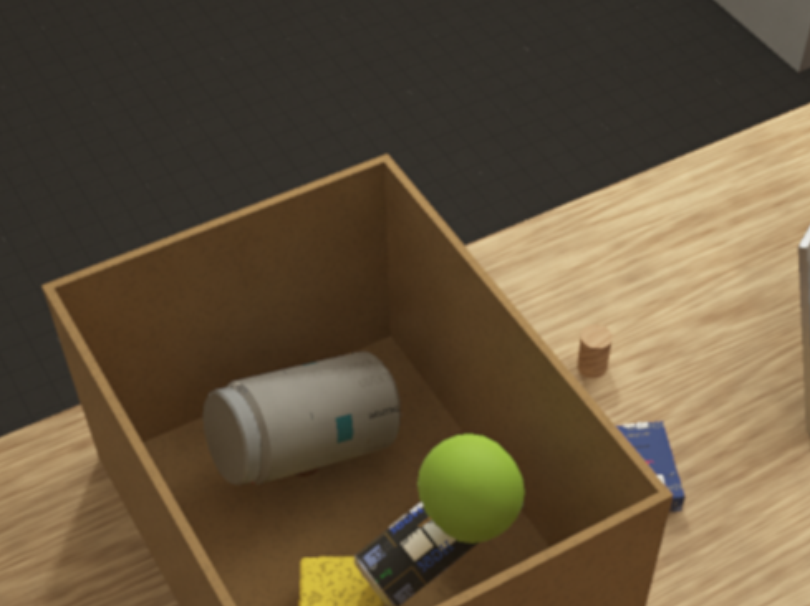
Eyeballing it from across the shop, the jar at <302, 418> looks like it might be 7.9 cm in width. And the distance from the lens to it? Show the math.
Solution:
Real size ≈ 8.4 cm
Edges: (290, 367), (315, 467)
Apparent size = √((315 - 290)² + (467 - 367)²) = 103 px
Focal length ≈ 1360 px
Depth = focal length · real size / apparent size = 1360 · 8.4 / 103 = 110.9 cm
